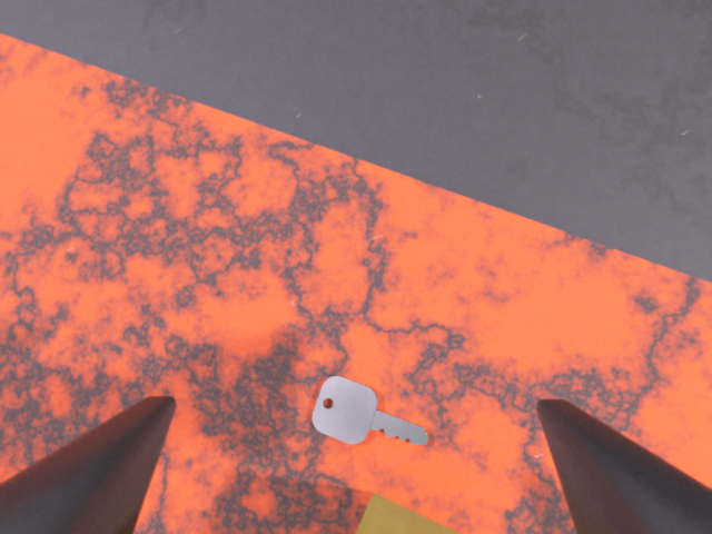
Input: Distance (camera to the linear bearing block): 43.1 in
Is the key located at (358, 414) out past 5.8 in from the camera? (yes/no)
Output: Yes
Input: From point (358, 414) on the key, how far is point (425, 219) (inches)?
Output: 3.1
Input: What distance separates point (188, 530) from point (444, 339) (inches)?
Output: 4.8
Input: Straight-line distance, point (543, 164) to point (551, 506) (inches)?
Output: 5
